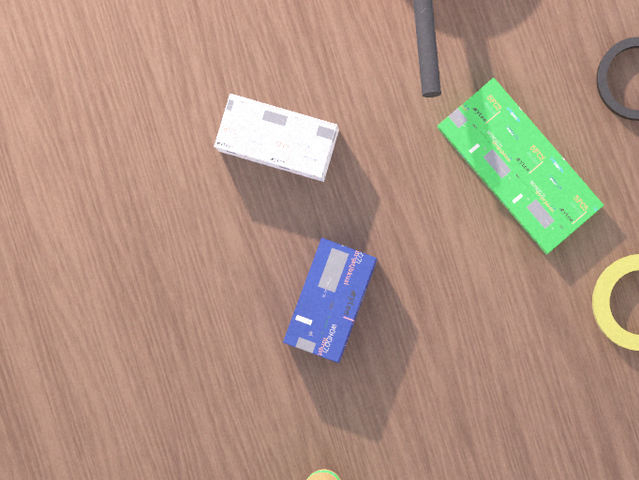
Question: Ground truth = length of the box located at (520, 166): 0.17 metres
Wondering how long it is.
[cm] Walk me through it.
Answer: True size: about 17.0 cm, as given
There's nothing to calculate: the length is 17.0 cm.
